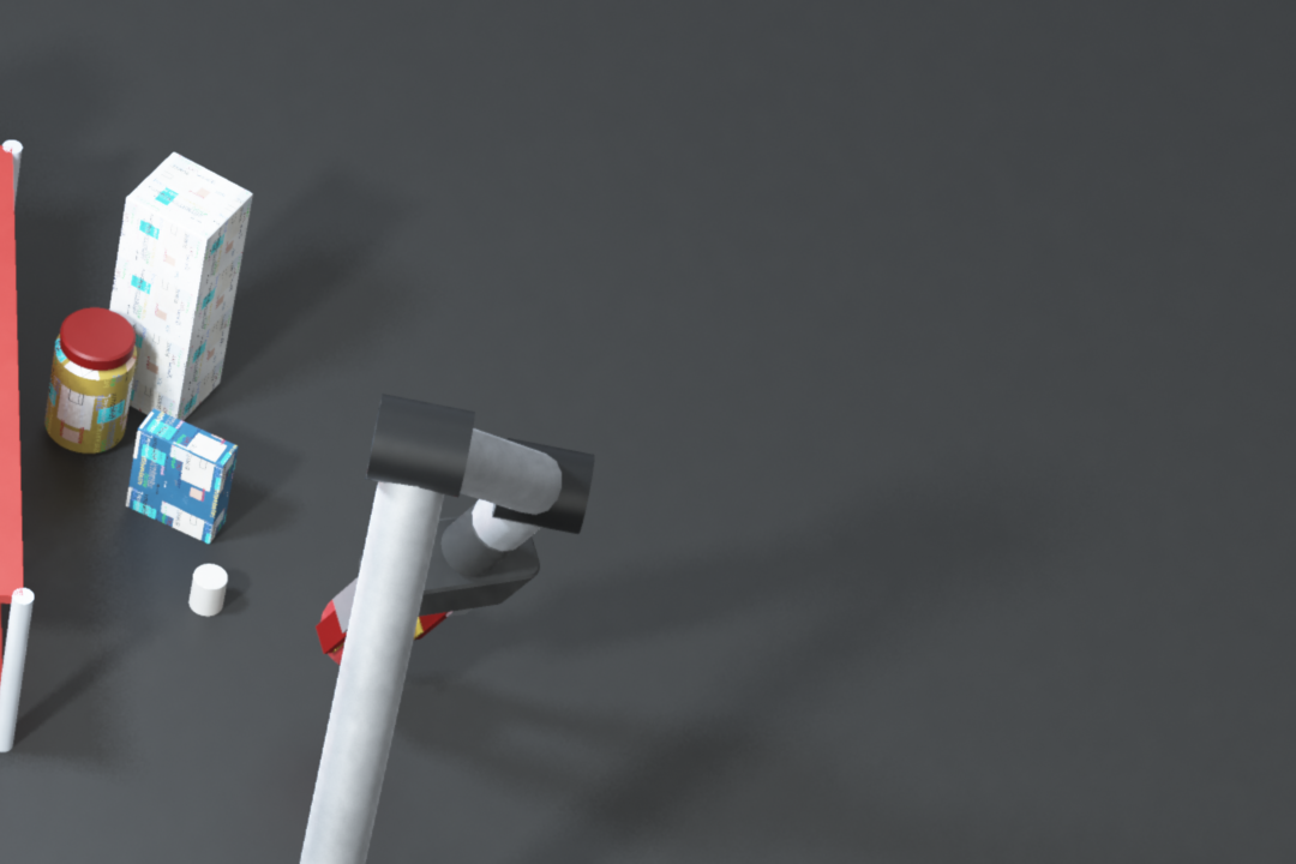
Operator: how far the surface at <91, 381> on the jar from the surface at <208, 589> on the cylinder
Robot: about 0.7 ft
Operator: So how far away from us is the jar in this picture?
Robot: about 12.2 ft
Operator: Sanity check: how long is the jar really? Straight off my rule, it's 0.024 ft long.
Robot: It looks closer to 0.4 ft, so I'd double-check that 0.024 ft.
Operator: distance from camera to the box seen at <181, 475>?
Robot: about 12.1 ft
